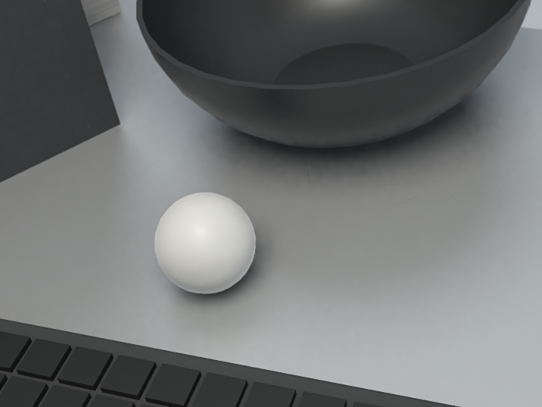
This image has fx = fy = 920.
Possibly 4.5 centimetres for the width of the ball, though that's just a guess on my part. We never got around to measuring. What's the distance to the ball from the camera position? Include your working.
Real size ≈ 4.2 cm
Endpoints: (154, 243), (255, 243)
Size in the image = 255 − 154 = 101 px
Depth = focal length × real size ÷ size in the image = 920 × 4.2 ÷ 101 = 38.3 cm
